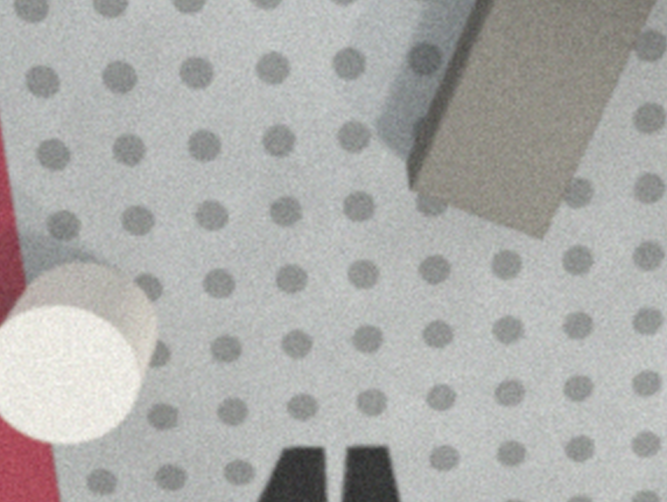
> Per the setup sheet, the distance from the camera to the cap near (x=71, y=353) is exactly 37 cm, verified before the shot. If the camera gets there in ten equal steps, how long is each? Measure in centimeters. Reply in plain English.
Going by the figure you gave, it's 3.7 cm.
